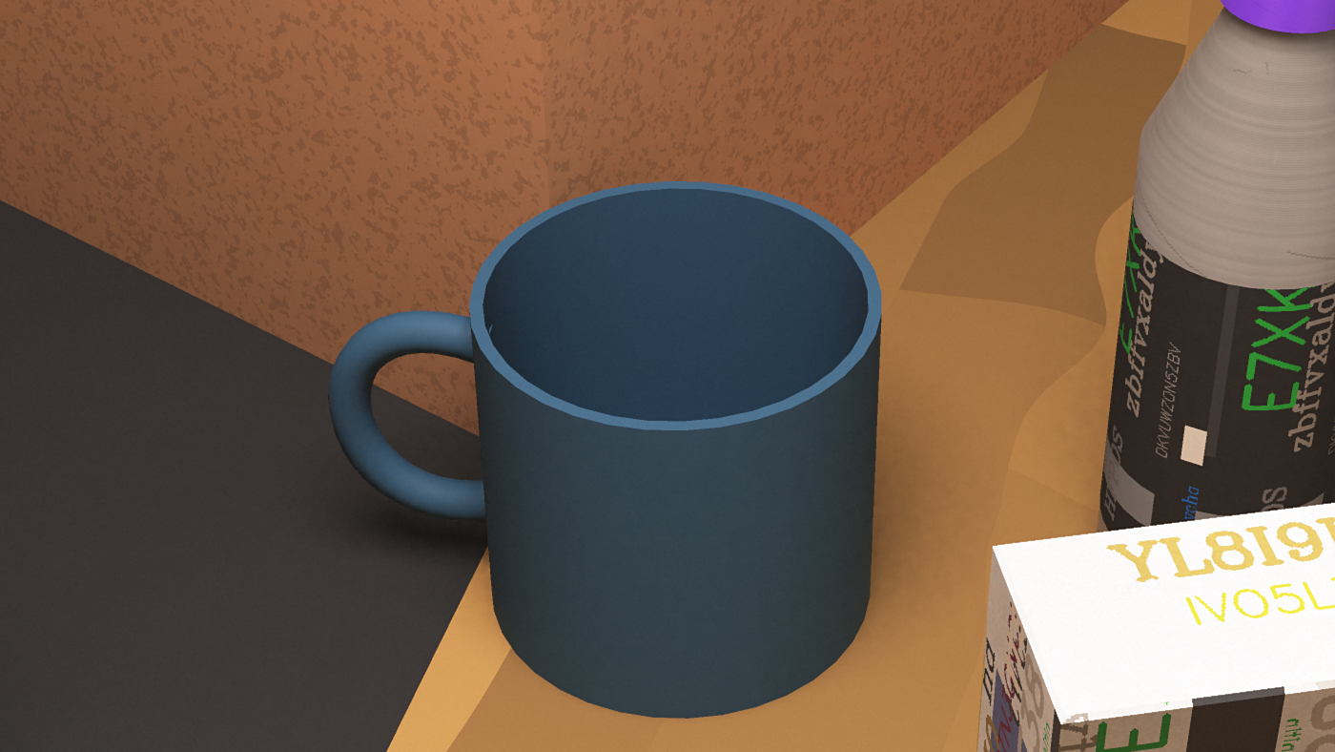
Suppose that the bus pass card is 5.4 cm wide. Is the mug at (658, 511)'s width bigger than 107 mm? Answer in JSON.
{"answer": true}
